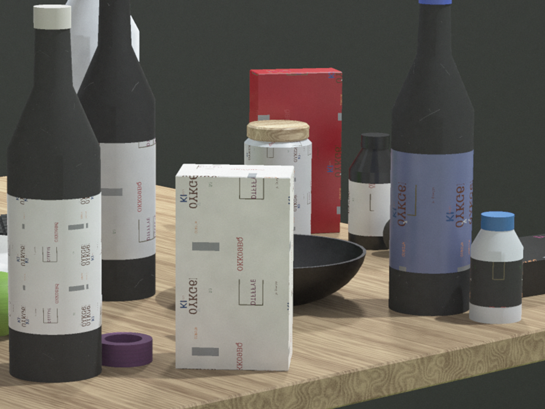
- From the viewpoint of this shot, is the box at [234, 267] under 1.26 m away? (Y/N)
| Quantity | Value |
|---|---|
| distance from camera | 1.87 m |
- N.
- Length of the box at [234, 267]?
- 0.16 m.
